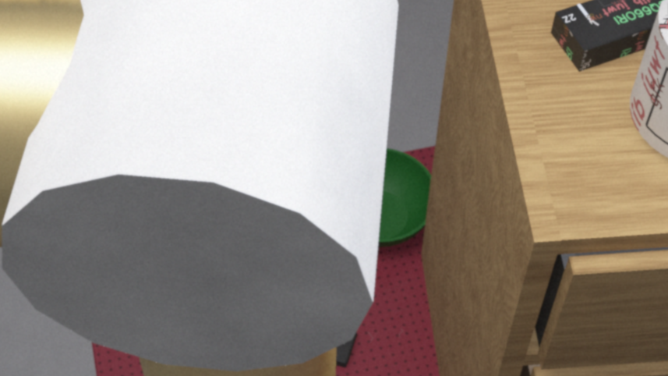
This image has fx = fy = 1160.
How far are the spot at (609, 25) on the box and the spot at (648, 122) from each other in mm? 75 mm.
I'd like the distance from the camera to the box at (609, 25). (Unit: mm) 705 mm.
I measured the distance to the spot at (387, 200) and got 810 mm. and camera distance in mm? 810 mm.
